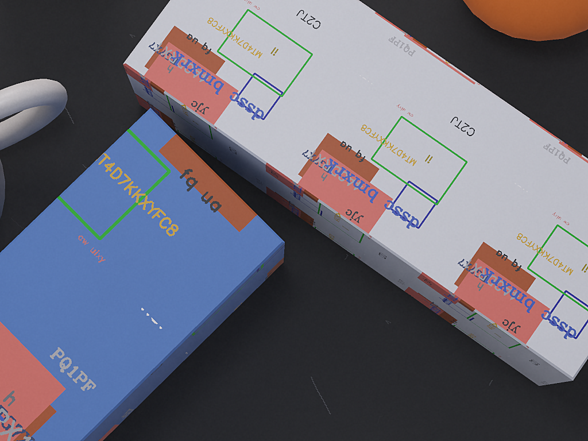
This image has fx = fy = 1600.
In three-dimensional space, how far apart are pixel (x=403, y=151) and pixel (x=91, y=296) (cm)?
12.3

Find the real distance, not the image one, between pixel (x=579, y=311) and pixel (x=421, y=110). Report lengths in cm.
9.1

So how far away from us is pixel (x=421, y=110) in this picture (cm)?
57.9

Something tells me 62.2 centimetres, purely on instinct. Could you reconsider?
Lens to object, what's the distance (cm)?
57.9

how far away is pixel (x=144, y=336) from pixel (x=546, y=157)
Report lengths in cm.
15.8

